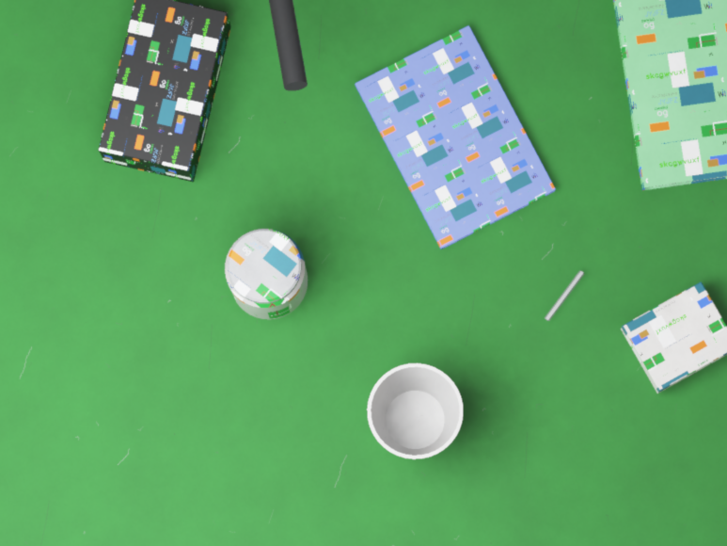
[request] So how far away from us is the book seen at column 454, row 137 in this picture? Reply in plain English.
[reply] The distance between the lens and the book seen at column 454, row 137 is 321 cm.
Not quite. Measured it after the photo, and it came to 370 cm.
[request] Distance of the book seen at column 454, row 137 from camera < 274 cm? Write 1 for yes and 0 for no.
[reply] 0
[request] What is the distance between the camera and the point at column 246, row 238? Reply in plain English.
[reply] Relative to the camera, the point at column 246, row 238 sits at a depth of 357 cm.
